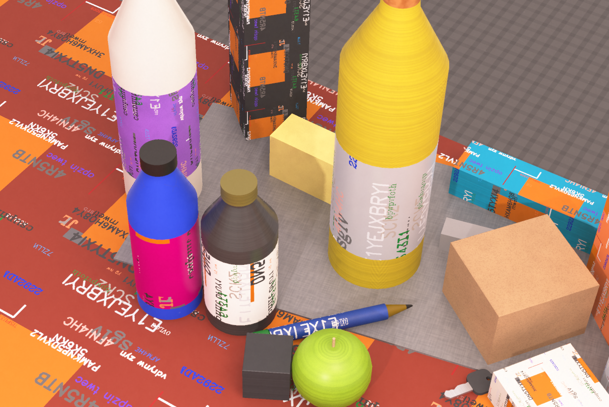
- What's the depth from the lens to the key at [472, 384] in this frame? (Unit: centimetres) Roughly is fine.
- Depth: 102 centimetres.
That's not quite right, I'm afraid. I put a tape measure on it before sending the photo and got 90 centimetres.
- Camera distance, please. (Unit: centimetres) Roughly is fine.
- 90 centimetres from the camera.
